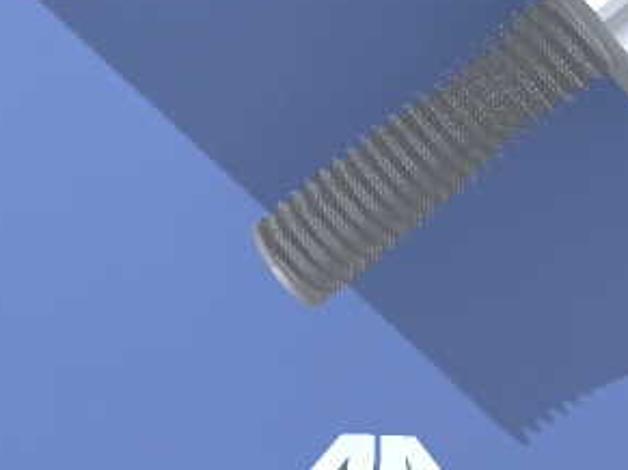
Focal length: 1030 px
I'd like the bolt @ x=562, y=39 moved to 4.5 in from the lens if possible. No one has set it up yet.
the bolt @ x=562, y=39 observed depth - 5.3 in
